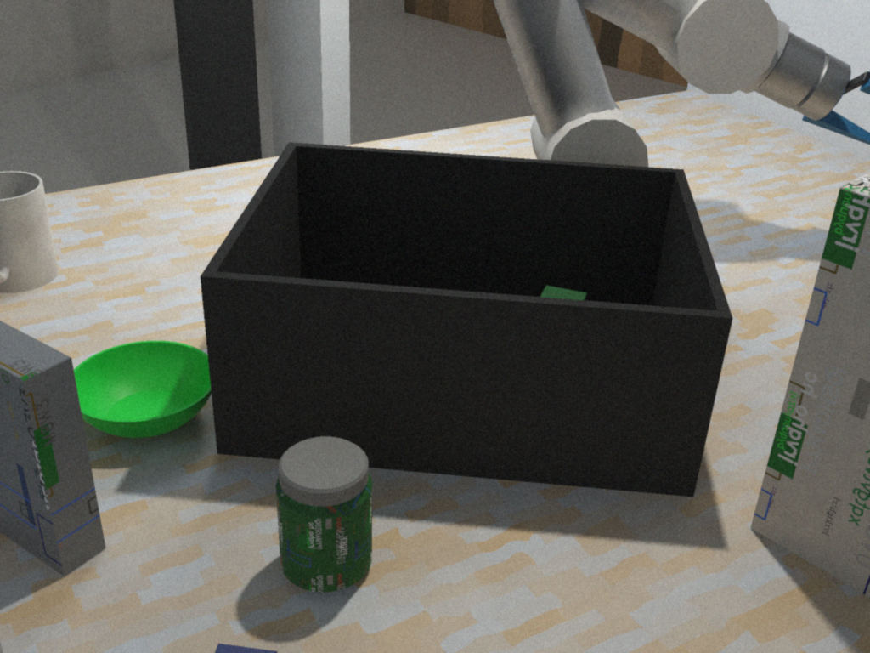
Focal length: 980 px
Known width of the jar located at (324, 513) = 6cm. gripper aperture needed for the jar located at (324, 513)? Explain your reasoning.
Actual span ≈ 6.0 cm (given)
No estimate is needed, so the answer is 6.0 cm.
